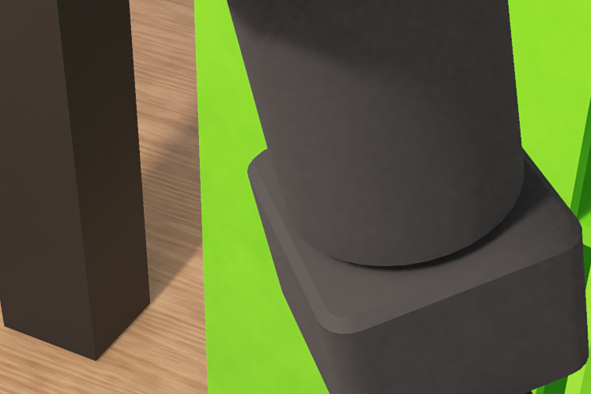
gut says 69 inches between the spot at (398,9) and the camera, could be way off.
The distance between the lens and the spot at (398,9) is 8 inches.
